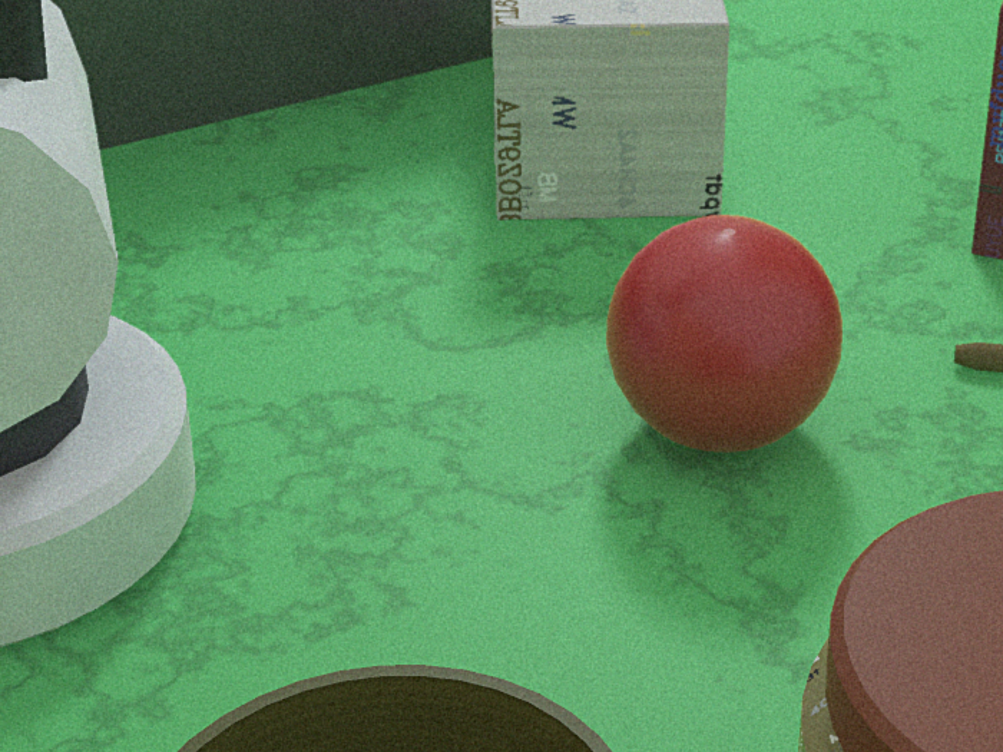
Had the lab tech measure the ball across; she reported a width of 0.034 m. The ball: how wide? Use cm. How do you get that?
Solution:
Physical size ≈ 3.4 cm (your figure)
There's nothing to calculate: the width is 3.4 cm.
